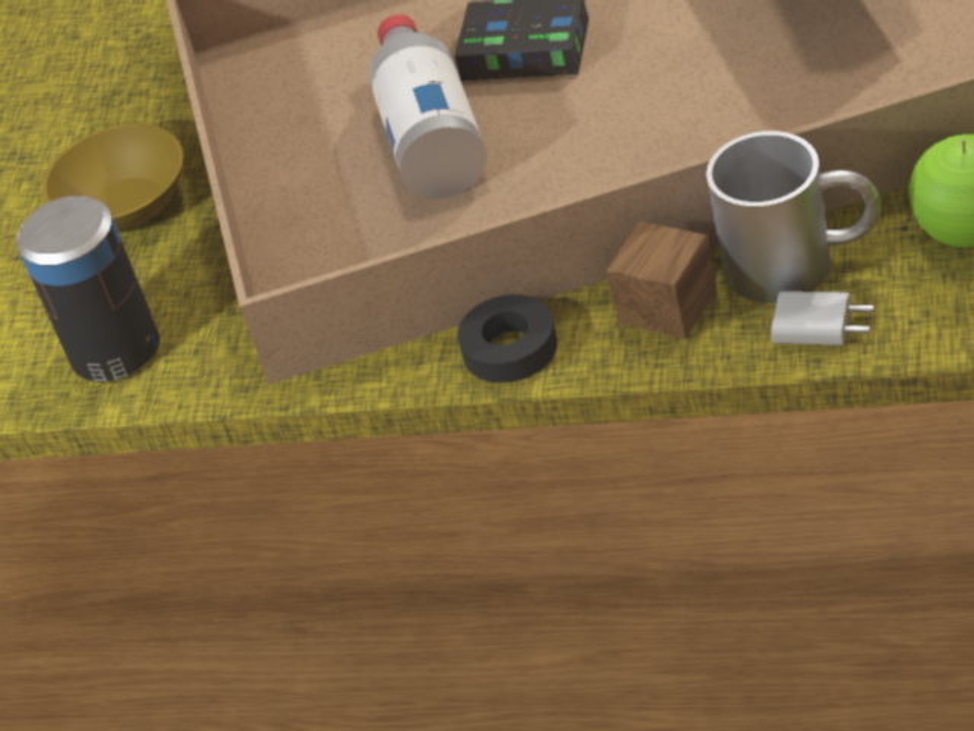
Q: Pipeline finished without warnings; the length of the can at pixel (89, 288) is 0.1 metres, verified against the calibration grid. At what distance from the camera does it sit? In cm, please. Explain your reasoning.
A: Actual size = 10.0 cm (as stated)
Edges: (50, 201), (128, 375)
Size in pixels = sqrt((128 - 50)**2 + (375 - 201)**2) = 191 px
Focal length ~ 2430 px
Distance from the camera = focal length * actual size / size in pixels = 2430 * 10.0 / 191 = 127.2 cm
